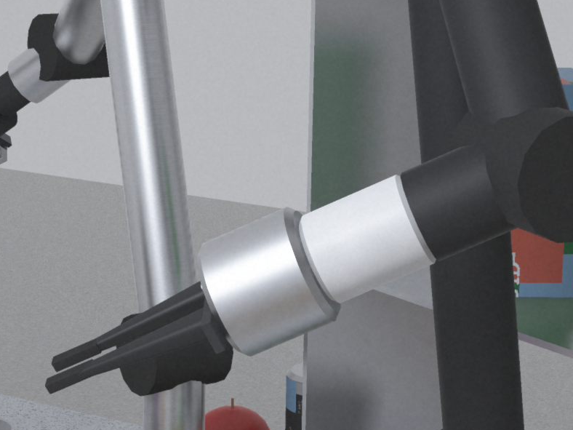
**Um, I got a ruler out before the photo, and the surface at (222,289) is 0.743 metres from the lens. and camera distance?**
I'll go with the given 0.743 metres.

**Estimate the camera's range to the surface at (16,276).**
Depth: 4.161 metres.

